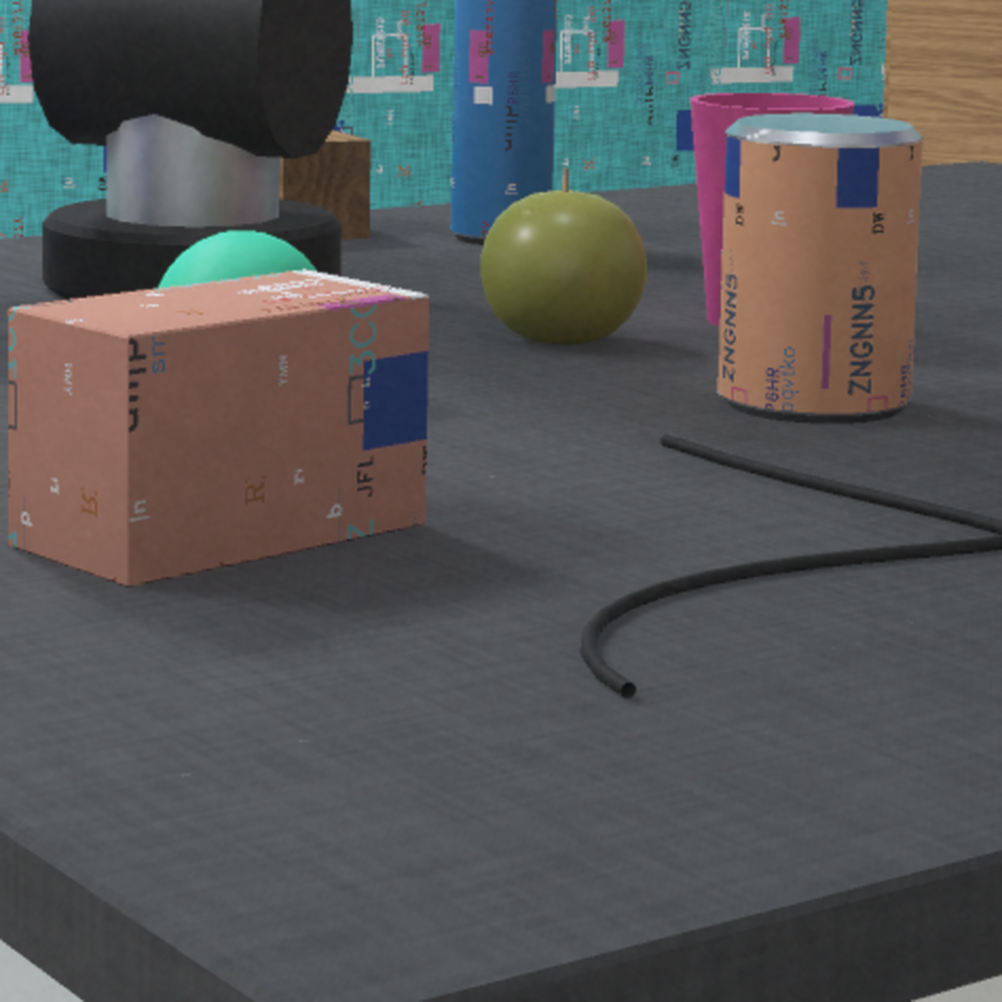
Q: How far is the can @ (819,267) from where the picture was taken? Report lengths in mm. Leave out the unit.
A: 1093
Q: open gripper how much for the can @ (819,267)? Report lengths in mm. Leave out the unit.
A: 72
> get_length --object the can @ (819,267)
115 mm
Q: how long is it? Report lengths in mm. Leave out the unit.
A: 115
